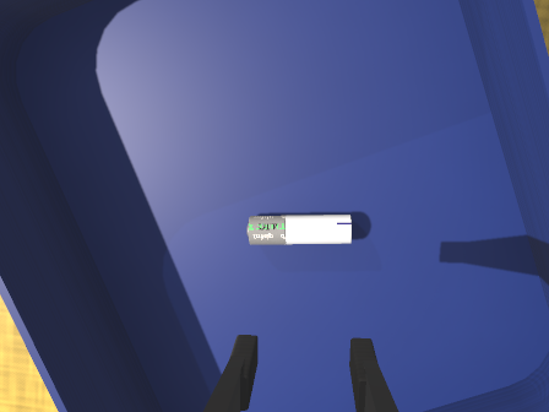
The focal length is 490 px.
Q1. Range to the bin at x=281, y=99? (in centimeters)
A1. 23.5

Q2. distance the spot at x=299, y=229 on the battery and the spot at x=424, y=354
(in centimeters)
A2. 9.8

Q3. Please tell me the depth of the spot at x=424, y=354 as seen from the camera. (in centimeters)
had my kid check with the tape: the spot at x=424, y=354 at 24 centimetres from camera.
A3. 24

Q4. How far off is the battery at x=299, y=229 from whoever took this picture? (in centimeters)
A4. 22

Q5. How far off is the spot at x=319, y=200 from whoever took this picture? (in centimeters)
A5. 23

